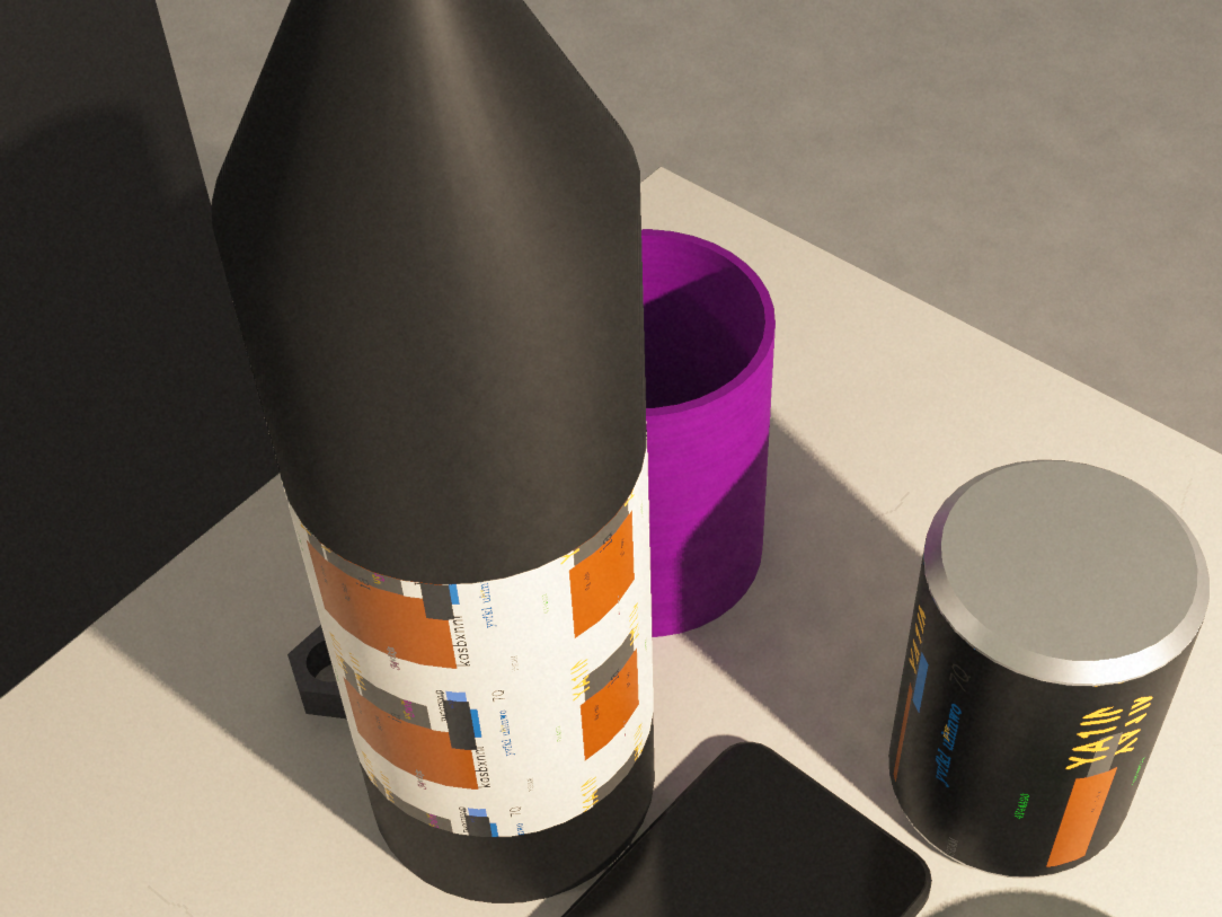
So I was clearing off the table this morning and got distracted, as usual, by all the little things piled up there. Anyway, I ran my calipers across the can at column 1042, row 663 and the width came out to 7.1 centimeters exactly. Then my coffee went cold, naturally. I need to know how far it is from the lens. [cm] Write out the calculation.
True size = 7.1 cm (given)
Edge pixels: (913, 619), (1164, 718)
Apparent size = sqrt((1164 - 913)**2 + (718 - 619)**2) = 270 px
Focal length ~ 1730 px
Depth = focal length * true size / apparent size = 1730 * 7.1 / 270 = 45.5 cm
